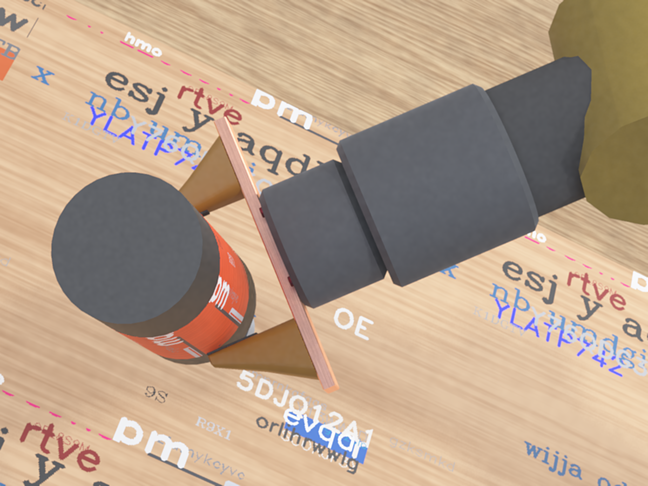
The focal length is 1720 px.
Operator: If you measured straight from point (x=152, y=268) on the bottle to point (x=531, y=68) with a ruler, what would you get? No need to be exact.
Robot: 214 cm
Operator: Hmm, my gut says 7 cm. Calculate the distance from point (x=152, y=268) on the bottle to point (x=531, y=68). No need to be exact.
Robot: 214 cm
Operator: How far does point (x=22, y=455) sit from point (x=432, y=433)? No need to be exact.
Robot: 28 cm
